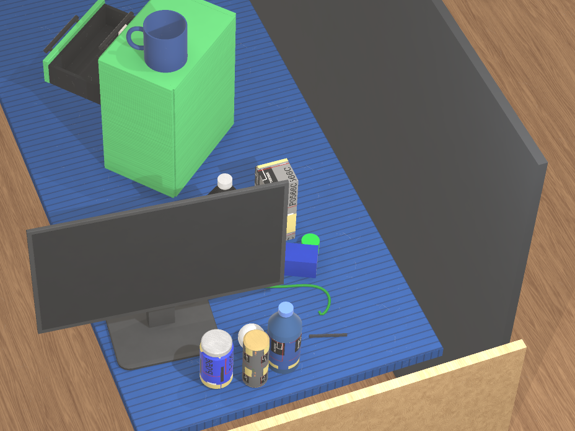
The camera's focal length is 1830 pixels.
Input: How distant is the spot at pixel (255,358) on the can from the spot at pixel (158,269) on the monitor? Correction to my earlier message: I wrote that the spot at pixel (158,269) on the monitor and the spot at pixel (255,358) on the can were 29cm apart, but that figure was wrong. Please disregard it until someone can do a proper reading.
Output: Approximately 26cm.
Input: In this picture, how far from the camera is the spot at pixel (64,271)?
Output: Depth: 358cm.
